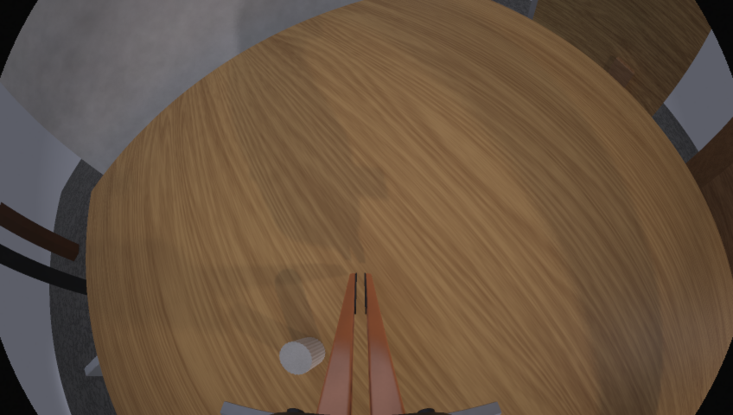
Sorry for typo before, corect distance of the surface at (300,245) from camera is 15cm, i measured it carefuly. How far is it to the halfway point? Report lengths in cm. 7.5cm
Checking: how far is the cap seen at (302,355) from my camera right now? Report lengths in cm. about 10.1cm
